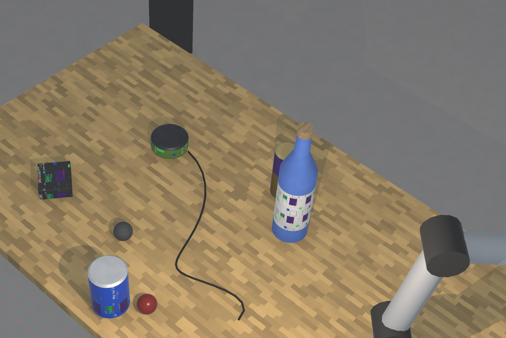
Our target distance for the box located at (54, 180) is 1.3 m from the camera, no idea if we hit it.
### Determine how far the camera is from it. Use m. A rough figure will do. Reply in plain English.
Along the camera's viewing axis, the box located at (54, 180) is 1.8 m out.

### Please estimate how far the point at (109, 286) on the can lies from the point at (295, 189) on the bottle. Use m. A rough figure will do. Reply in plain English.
From the point at (109, 286) on the can to the point at (295, 189) on the bottle it is 0.4 m.

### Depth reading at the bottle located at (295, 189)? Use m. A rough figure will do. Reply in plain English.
The scene depth at the bottle located at (295, 189) is 1.7 m.

